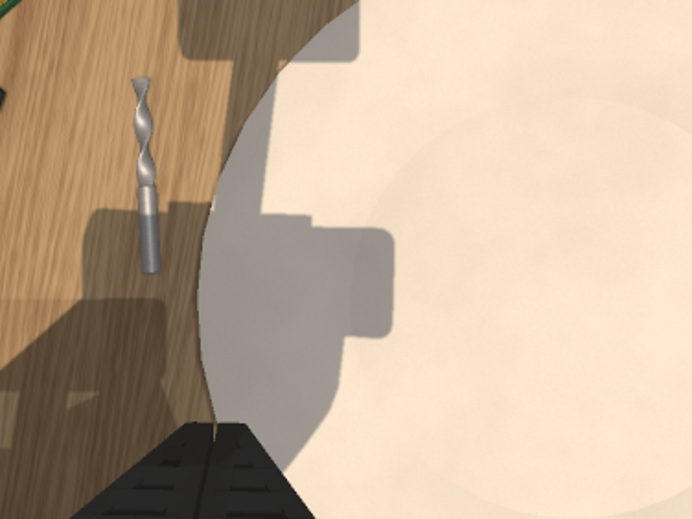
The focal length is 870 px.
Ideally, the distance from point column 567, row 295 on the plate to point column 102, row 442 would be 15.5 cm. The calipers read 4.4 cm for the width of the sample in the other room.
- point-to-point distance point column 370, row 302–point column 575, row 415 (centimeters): 7.6
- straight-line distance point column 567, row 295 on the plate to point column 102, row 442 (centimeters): 17.6
